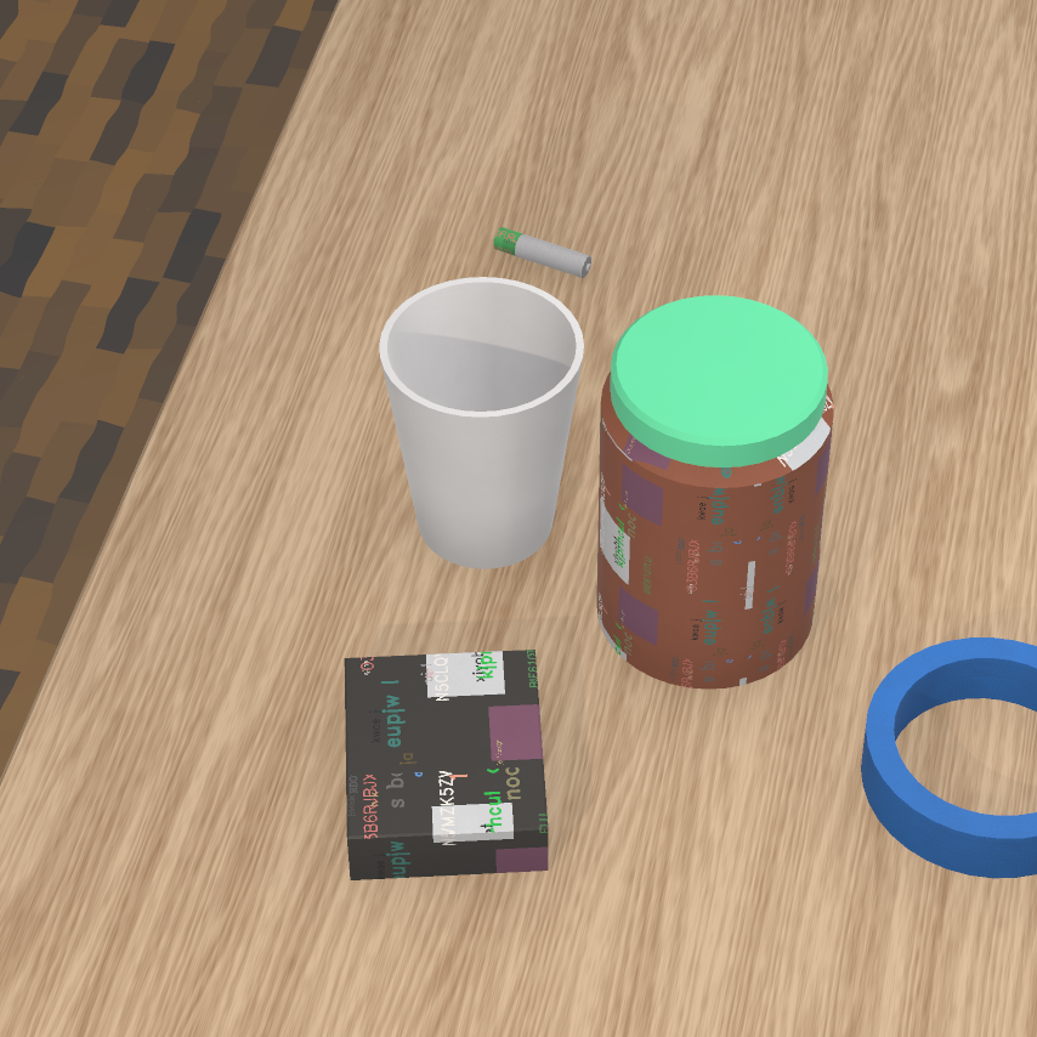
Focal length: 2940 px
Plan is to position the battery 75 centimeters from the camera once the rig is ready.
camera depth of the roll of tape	106.9 centimeters
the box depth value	108.1 centimeters
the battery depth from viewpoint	130.4 centimeters
